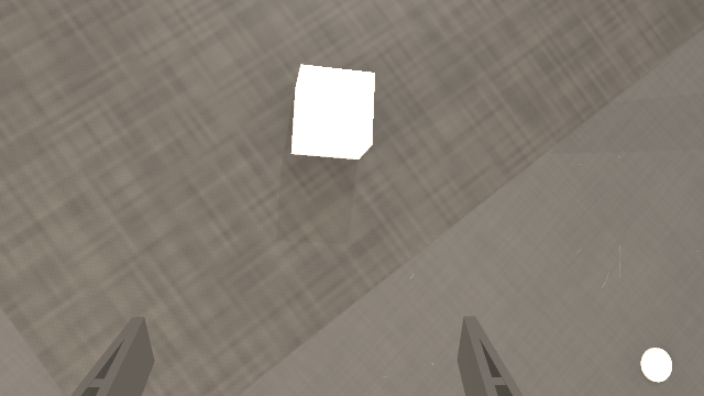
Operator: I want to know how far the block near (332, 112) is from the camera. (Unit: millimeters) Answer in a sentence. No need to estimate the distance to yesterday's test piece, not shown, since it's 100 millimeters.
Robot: That's 245 millimeters.
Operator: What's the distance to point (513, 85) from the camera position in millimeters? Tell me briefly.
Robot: 303 millimeters or so.
